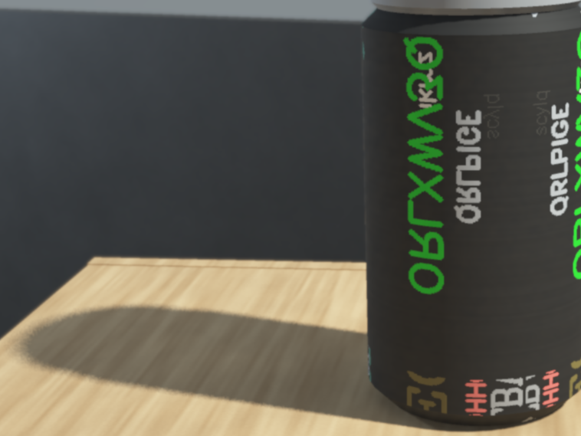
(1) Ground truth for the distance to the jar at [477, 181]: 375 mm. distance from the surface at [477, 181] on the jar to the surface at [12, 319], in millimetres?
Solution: 927
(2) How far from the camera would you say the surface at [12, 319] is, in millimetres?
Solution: 1238
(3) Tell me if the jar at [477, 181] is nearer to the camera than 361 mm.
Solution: No
